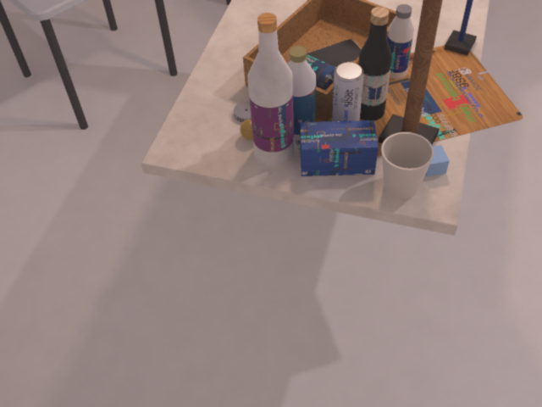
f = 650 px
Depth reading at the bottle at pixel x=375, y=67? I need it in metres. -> 1.18
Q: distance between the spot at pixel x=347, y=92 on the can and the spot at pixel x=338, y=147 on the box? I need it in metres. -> 0.11
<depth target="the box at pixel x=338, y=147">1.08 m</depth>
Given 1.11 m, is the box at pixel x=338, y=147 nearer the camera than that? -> Yep
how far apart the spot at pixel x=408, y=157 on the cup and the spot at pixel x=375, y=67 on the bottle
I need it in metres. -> 0.16
